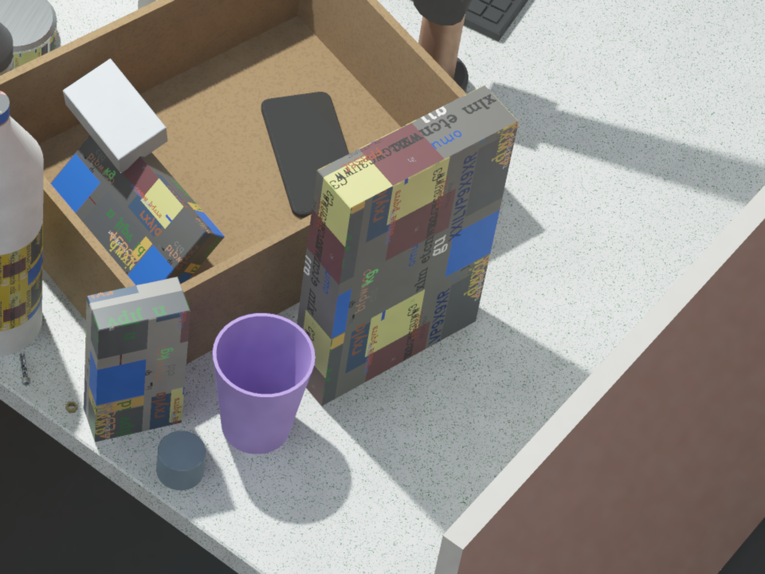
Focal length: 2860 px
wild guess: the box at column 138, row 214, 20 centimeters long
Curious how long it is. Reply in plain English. Along its longest axis, the box at column 138, row 214 measures 17 centimeters.
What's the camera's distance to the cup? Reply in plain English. The depth of the cup is 261 centimeters.
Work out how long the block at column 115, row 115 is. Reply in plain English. The true length of the block at column 115, row 115, not its pixel size, is 9 centimeters.
